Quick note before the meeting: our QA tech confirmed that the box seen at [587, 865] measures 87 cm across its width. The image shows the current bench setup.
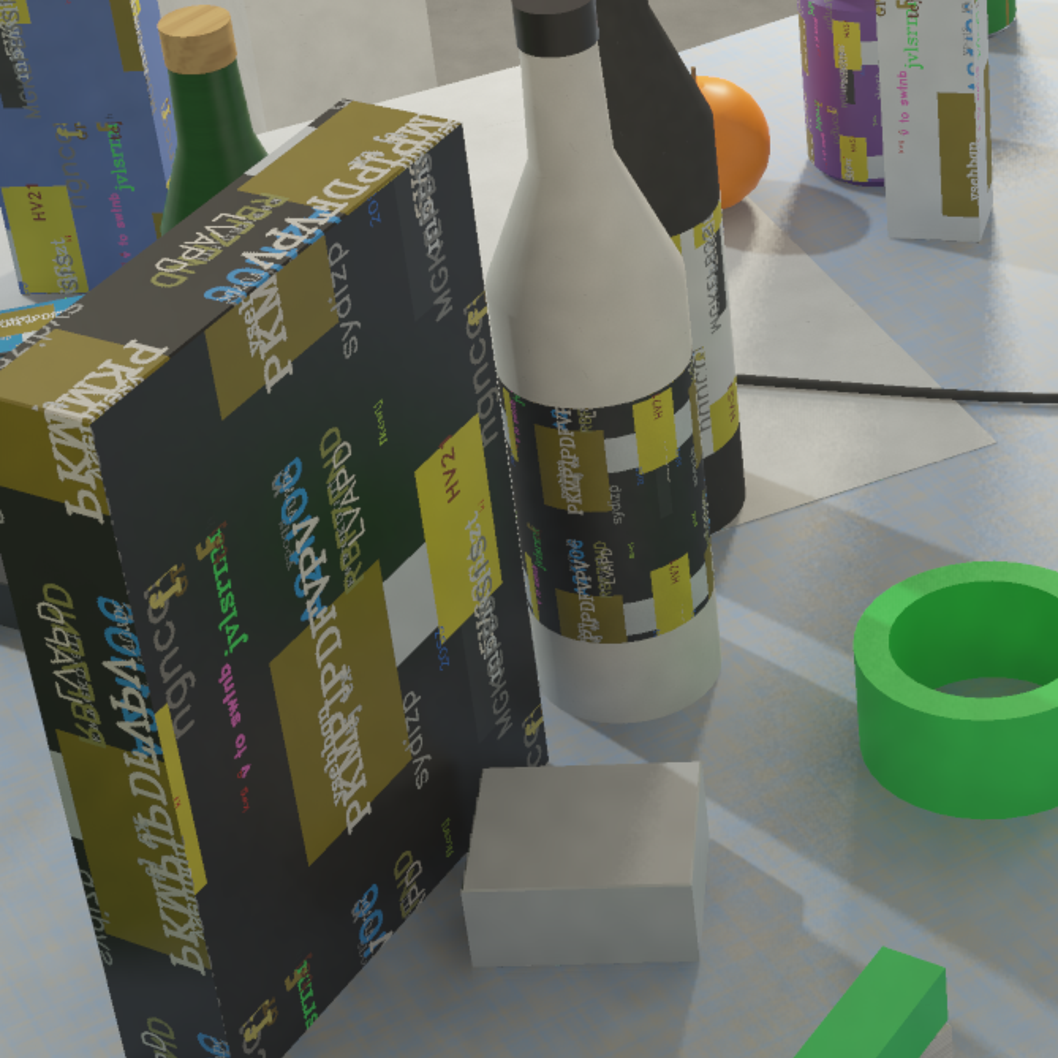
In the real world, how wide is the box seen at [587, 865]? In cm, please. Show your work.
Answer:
87 cm can't be right, so I'll go by the picture.
Depth ≈ 115.9 cm
Edge pixels: (465, 867), (705, 861)
Span in pixels = √((705 - 465)² + (867 - 861)²) = 240 px
Focal length ≈ 3190 px
True span = depth × span in pixels / focal length = 115.9 × 240 / 3190 = 8.7 cm
